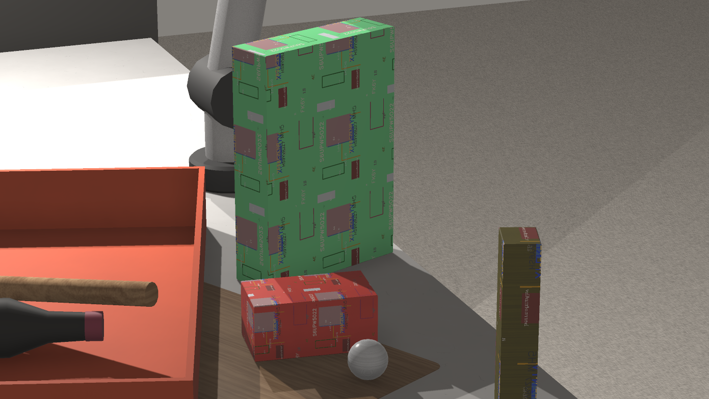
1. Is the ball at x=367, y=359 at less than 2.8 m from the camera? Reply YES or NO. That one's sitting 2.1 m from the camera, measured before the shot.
YES
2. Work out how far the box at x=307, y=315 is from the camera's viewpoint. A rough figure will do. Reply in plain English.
Seen from the camera, the box at x=307, y=315 lies at a depth of 2.2 m.
